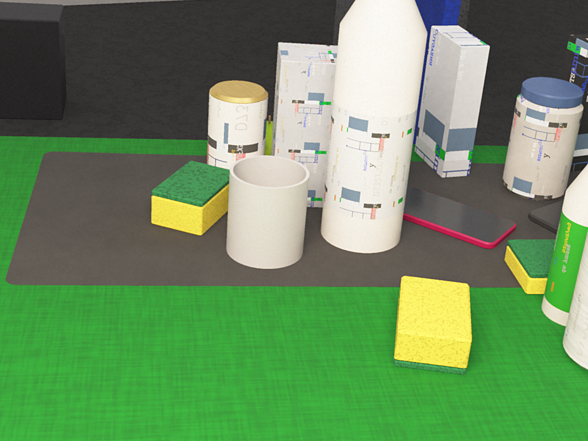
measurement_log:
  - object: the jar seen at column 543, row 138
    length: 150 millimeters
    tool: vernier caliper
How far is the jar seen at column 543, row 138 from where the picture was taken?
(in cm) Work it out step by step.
Actual size ≈ 15.0 cm, as given
Endpoints: (530, 199), (554, 79)
Size in the image = √((554 - 530)² + (199 - 79)²) = 122 px
Focal length ≈ 990 px
Depth = focal length · actual size / size in the image = 990 · 15.0 / 122 = 121.7 cm
